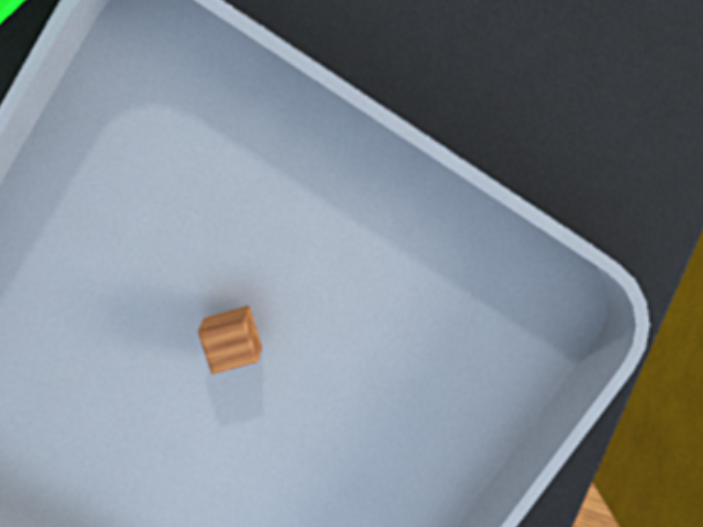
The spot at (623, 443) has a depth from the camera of 116.9 cm.
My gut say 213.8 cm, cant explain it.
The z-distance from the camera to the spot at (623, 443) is 116.9 cm.
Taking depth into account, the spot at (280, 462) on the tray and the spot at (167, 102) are 18 cm apart.
